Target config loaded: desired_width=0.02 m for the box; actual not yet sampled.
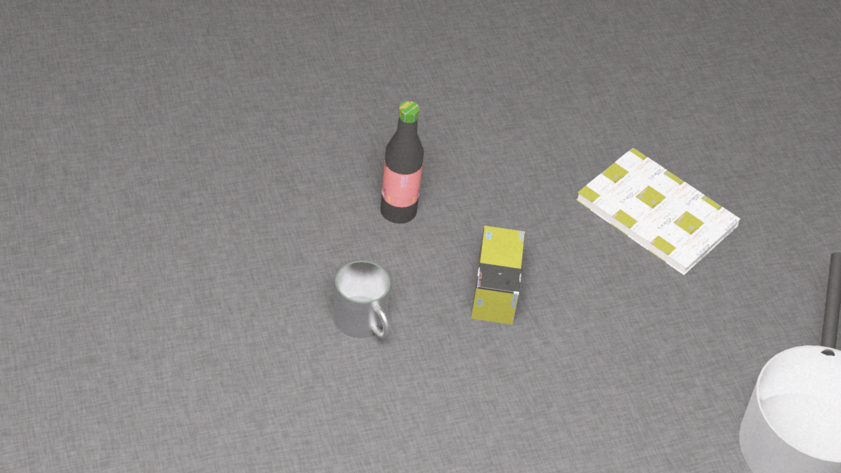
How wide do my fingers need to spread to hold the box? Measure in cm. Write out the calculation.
Distance ≈ 230.5 cm
Opposite edges: (477, 272), (519, 277)
Apparent span = √((519 - 477)² + (277 - 272)²) = 42 px
Focal length ≈ 1520 px
Real span = distance × apparent span / focal length = 230.5 × 42 / 1520 = 6.4 cm
